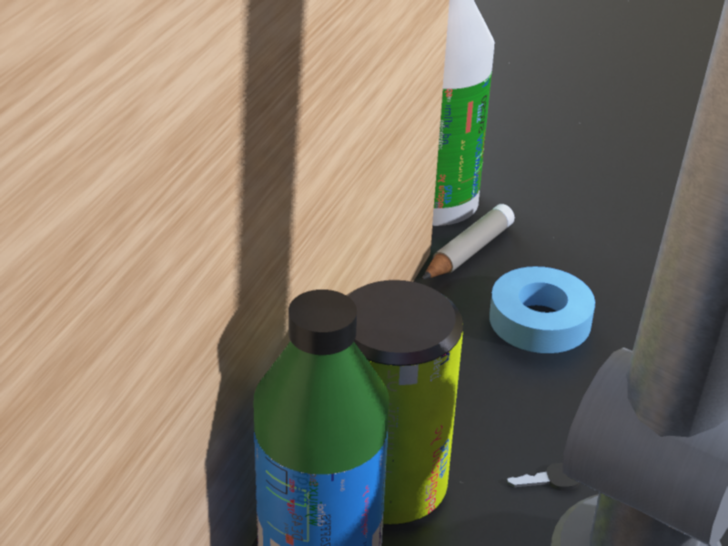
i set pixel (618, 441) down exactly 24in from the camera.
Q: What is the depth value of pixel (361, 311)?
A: about 27.2in
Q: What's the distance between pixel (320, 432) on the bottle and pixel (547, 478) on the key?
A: about 8.7in
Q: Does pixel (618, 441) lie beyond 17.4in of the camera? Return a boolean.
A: true
